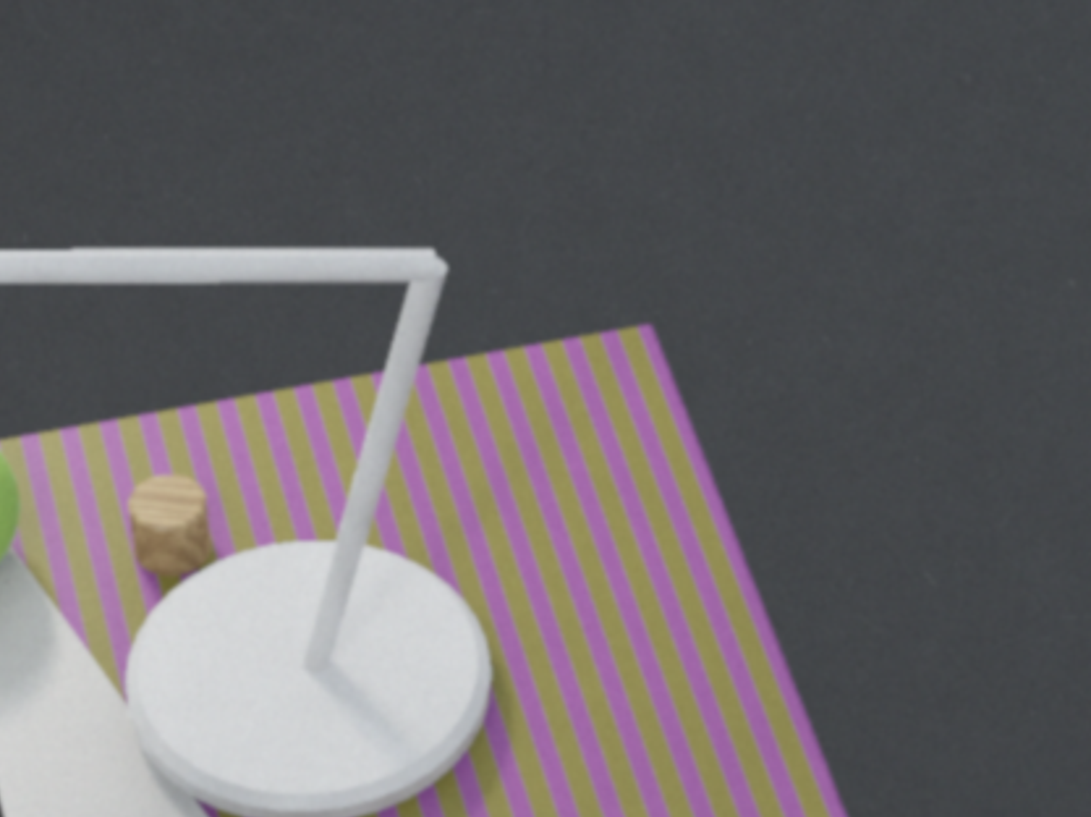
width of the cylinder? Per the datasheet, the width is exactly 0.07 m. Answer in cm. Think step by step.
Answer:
True span = 7.0 cm (given)
Answer: 7.0 cm
